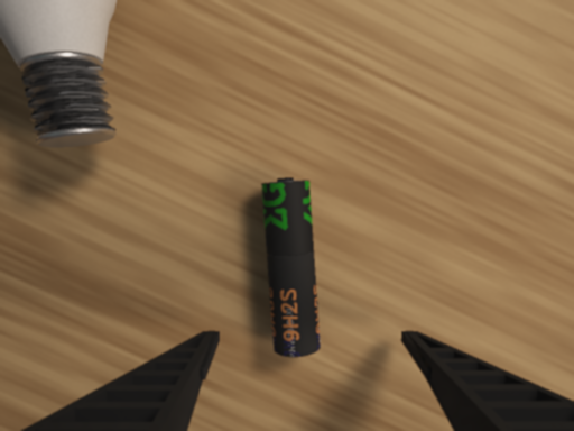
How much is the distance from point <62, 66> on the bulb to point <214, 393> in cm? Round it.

approx 13 centimeters

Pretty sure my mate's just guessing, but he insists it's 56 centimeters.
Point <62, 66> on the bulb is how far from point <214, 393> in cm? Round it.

About 13 centimeters.

